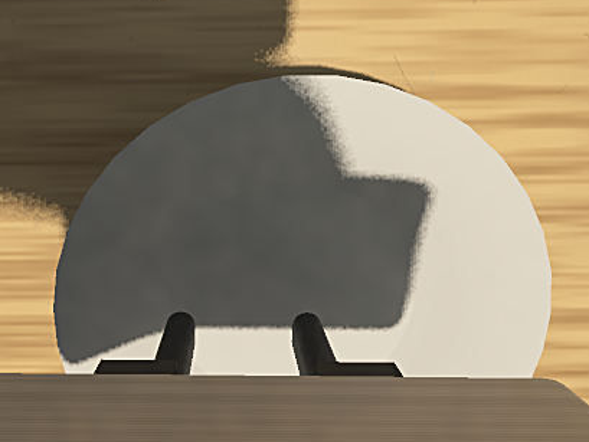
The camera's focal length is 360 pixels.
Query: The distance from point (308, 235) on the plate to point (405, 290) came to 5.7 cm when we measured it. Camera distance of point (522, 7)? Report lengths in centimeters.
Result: 16.7 cm.
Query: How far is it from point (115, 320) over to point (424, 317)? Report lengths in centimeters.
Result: 15.1 cm.
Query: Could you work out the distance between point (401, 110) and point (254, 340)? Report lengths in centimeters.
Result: 13.2 cm.
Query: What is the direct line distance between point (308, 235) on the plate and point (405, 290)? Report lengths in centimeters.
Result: 5.7 cm.
